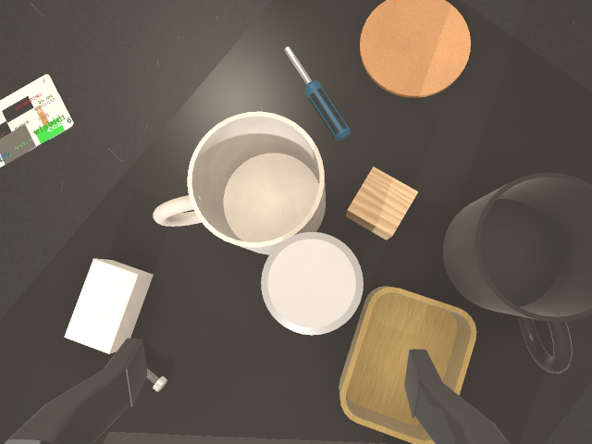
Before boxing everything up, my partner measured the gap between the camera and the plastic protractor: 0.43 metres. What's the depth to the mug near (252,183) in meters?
0.384 metres
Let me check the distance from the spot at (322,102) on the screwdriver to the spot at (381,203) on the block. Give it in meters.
0.098 metres
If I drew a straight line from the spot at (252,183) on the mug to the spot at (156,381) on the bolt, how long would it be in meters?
0.17 metres
